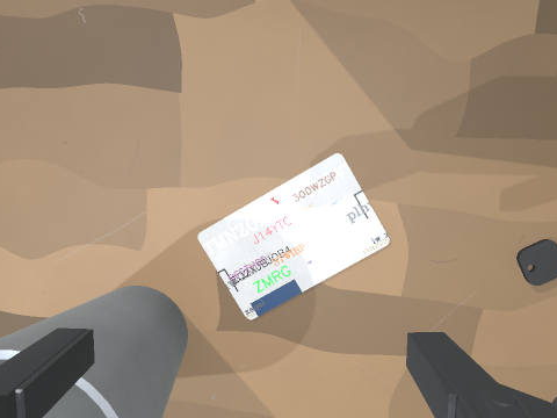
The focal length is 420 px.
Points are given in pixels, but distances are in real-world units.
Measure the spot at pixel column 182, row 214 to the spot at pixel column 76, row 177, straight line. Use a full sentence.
The spot at pixel column 182, row 214 and the spot at pixel column 76, row 177 are 59 mm apart.
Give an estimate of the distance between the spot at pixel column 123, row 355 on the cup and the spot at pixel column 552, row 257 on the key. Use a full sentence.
Measured in 3D, the distance from the spot at pixel column 123, row 355 on the cup to the spot at pixel column 552, row 257 on the key is 203 mm.
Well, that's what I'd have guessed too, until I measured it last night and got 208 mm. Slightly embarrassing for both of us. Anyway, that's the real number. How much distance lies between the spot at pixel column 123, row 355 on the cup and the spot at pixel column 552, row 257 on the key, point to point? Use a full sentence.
The 3D distance between the spot at pixel column 123, row 355 on the cup and the spot at pixel column 552, row 257 on the key comes to 208 mm.
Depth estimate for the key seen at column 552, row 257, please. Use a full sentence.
The camera is separated from the key seen at column 552, row 257 by 214 mm.
